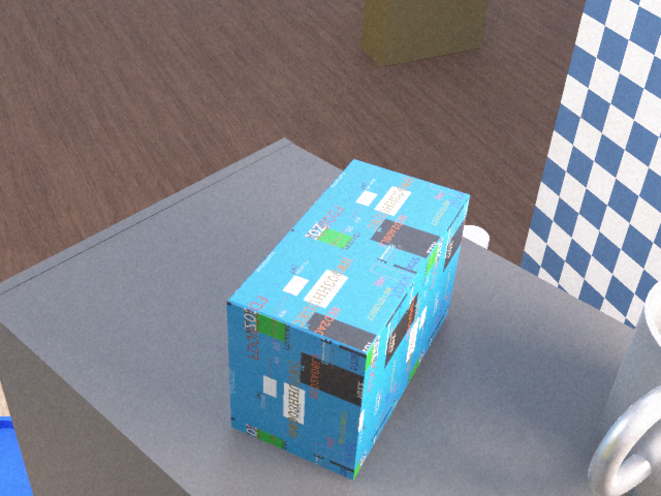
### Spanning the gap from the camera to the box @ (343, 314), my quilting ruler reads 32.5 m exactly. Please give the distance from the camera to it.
32.5 m can't be right. It looks like about 32.5 cm.

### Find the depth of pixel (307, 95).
approximately 260.6 cm

